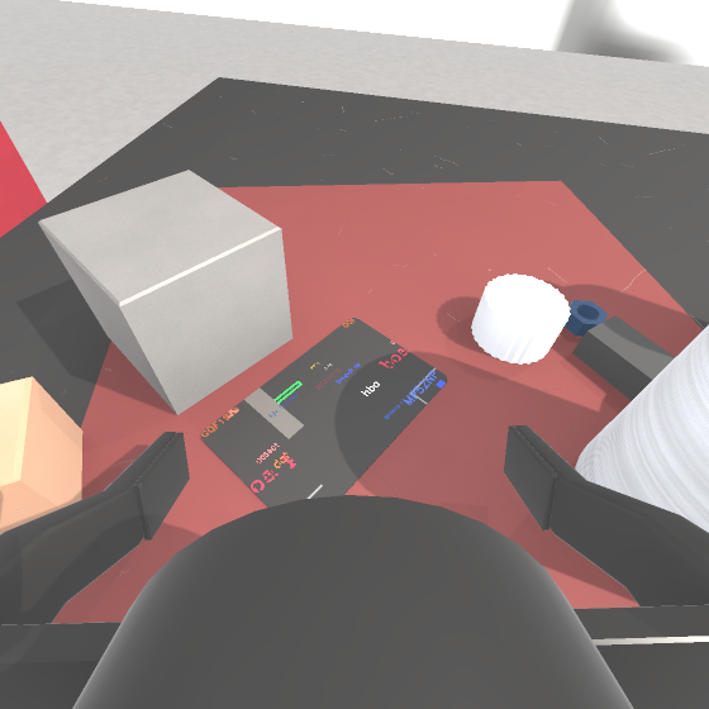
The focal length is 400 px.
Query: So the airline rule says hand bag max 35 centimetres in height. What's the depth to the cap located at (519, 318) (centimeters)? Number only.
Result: 16.5
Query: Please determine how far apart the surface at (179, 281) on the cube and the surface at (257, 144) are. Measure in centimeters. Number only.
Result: 23.8
